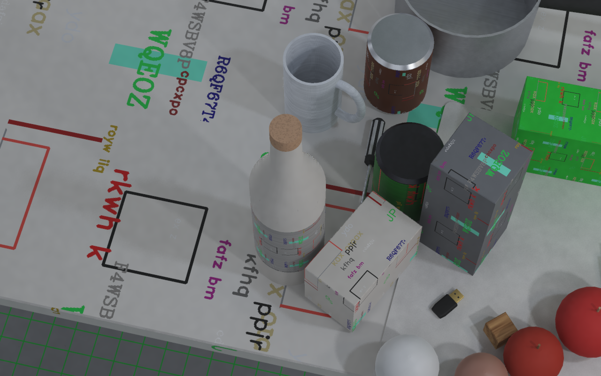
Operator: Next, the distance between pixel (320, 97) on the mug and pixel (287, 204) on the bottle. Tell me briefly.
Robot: Around 0.22m.
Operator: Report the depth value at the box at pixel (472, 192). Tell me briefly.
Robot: 1.27m or so.
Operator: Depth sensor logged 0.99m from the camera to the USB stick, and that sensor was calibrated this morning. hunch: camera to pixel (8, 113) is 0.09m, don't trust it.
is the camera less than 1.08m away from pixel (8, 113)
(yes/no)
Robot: No.
